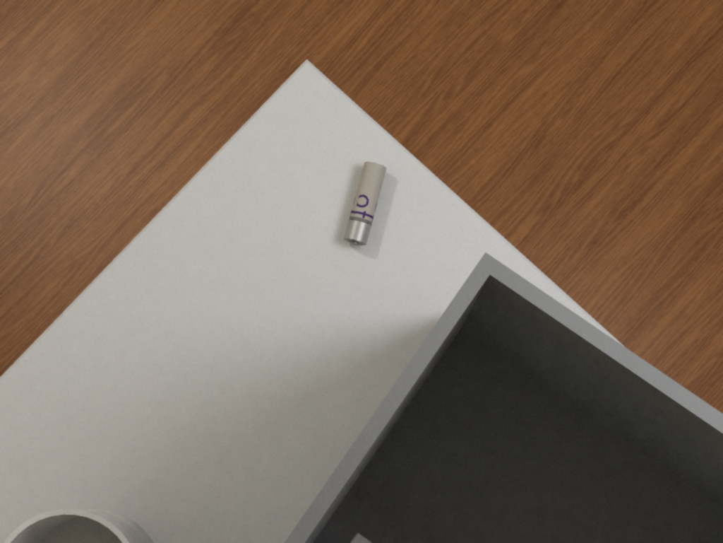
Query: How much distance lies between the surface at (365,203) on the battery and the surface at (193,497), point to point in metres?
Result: 0.206
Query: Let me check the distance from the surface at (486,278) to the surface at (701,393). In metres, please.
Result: 0.897
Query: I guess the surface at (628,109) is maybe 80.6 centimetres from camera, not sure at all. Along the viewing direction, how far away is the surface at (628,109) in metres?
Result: 1.618
